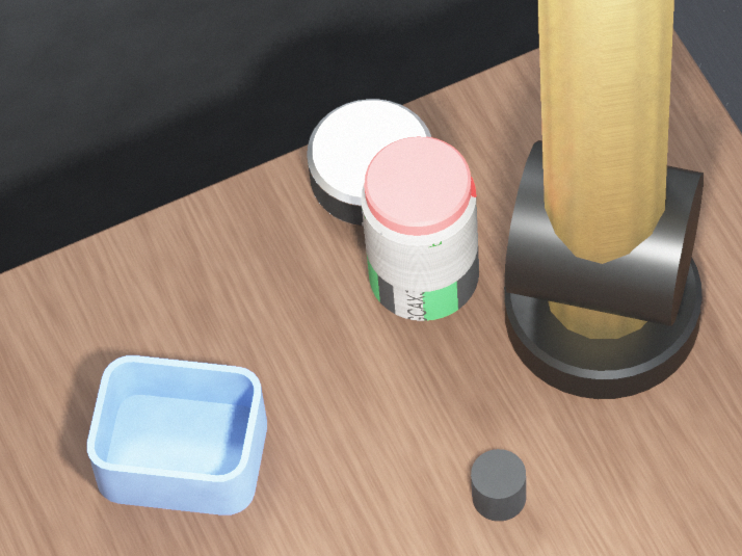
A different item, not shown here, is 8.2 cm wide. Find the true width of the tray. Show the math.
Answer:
Depth ≈ 185.4 cm
Edges: (91, 425), (263, 444)
Span in pixels = sqrt((263 - 91)^2 + (444 - 425)^2) = 173 px
Focal length ≈ 2950 px
Actual span = depth * span in pixels / focal length = 185.4 * 173 / 2950 = 10.9 cm
